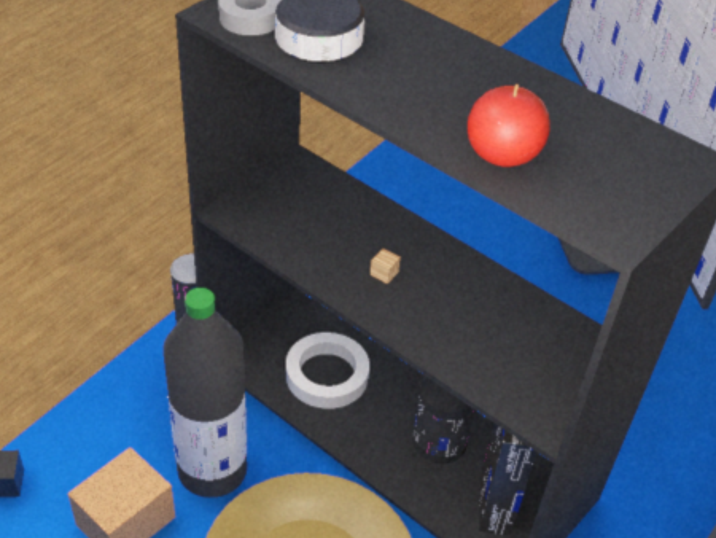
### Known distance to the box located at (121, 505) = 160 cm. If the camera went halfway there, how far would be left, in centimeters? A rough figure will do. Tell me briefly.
Going by the figure you gave, it's 80 cm.

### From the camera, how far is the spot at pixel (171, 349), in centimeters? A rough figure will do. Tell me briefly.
The camera is 152 cm from the spot at pixel (171, 349).

